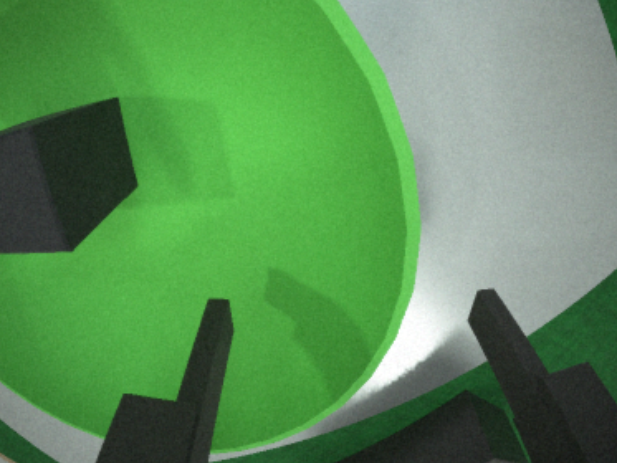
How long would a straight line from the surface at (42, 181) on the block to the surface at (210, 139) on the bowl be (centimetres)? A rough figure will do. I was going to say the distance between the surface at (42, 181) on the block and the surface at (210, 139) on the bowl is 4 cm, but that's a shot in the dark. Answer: About 5 cm, straight-line.
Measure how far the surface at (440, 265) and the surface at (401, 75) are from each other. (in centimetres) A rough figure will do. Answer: Roughly 7 cm.
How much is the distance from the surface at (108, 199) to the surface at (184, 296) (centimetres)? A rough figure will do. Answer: Straight line: 6 cm.
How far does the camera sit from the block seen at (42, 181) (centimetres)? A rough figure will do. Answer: Maybe 6 cm.
